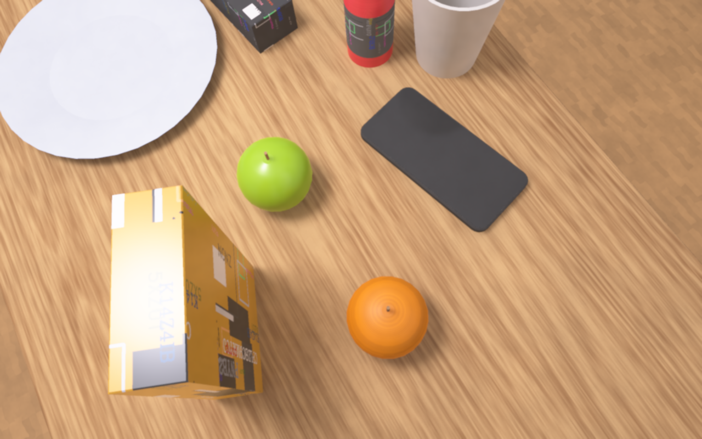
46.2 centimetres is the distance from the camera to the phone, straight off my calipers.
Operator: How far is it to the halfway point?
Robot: It works out to 23.1 centimetres.
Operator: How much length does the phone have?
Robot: It's 14.6 centimetres long.
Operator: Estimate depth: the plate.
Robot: It's 51.6 centimetres away.
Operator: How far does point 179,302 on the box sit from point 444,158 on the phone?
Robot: 28.2 centimetres
